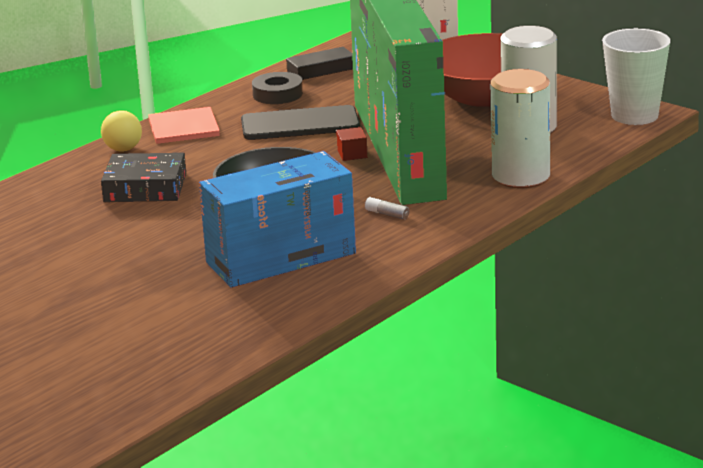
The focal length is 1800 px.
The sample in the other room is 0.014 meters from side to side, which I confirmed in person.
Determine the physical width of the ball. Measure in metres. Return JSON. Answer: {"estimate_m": 0.05}
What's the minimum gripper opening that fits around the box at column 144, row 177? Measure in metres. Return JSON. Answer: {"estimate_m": 0.09}
